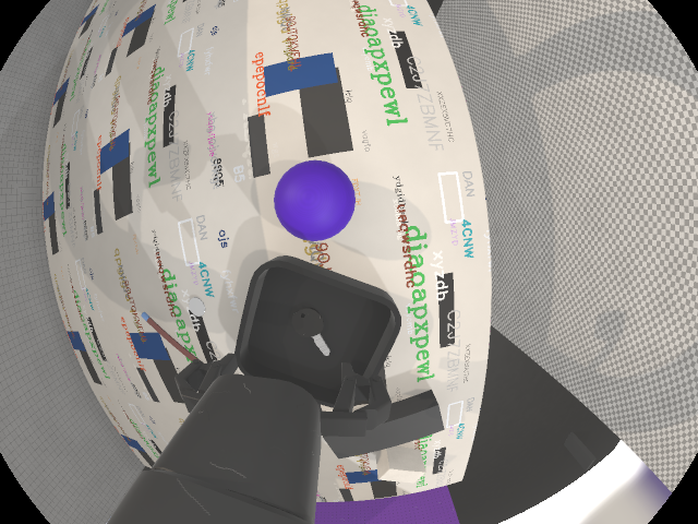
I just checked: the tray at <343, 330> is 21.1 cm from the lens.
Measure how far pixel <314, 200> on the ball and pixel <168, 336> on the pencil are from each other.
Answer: I get 22.6 cm.
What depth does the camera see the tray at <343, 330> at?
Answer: 21.1 cm.
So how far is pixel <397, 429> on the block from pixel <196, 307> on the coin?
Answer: Straight line: 23.5 cm.
